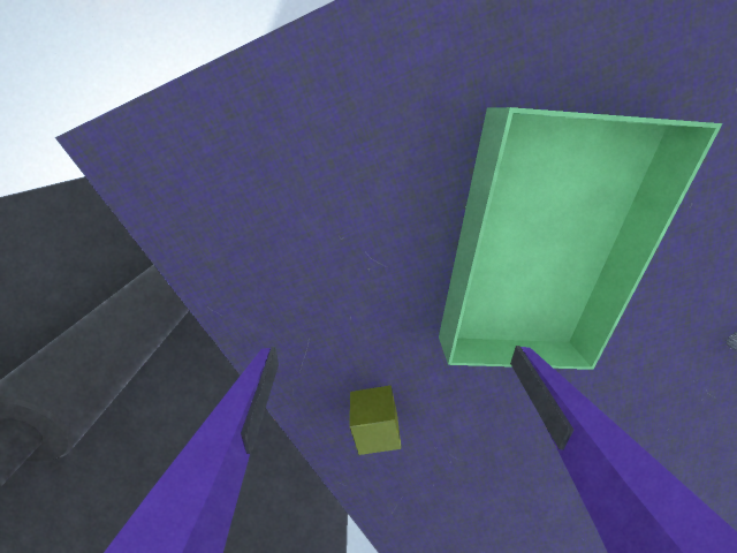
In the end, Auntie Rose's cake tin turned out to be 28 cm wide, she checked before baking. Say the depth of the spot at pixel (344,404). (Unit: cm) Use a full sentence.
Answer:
The spot at pixel (344,404) has a depth from the camera of 32 cm.
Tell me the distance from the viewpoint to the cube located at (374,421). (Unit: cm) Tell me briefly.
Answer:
The depth of the cube located at (374,421) is 27 cm.
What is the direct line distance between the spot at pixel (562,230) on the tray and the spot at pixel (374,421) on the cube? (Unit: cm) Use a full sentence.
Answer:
The spot at pixel (562,230) on the tray and the spot at pixel (374,421) on the cube are 21 cm apart.
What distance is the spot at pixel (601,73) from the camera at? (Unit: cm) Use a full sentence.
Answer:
Seen from the camera, the spot at pixel (601,73) lies at a depth of 19 cm.
